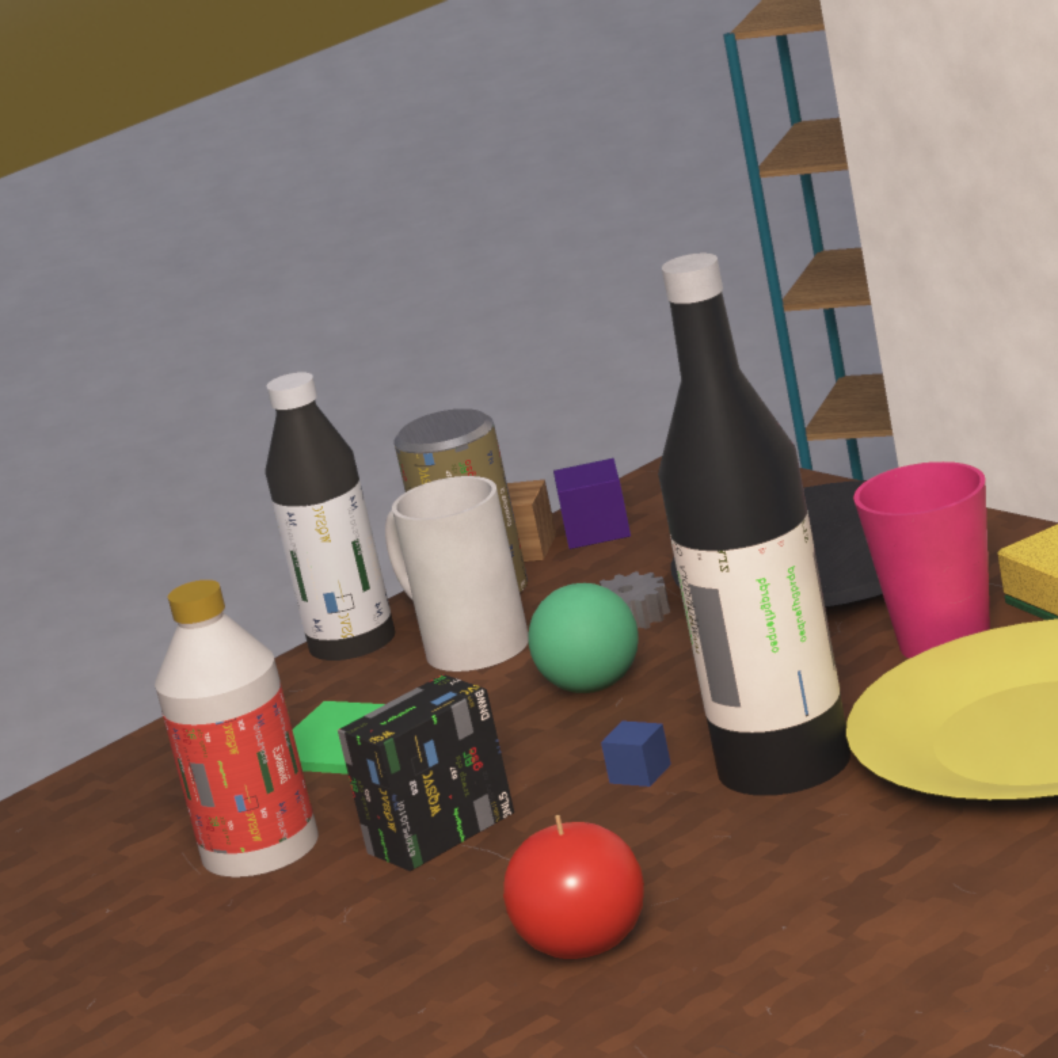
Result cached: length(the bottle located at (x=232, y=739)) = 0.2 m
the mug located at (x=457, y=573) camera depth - 2.34 m
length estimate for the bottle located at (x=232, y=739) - 0.2 m
